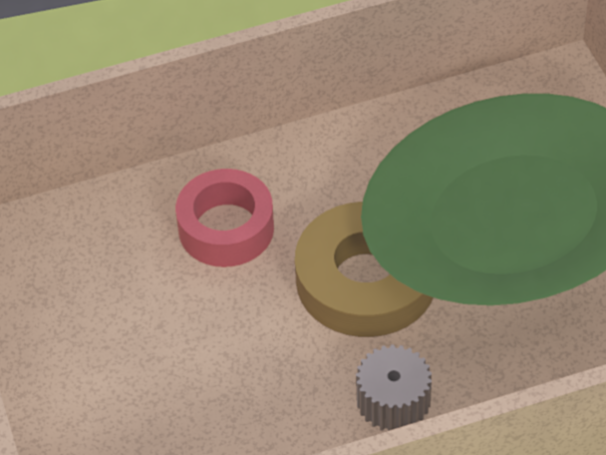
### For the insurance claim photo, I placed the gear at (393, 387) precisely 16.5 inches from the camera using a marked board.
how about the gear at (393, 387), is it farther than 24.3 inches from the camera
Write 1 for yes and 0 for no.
0

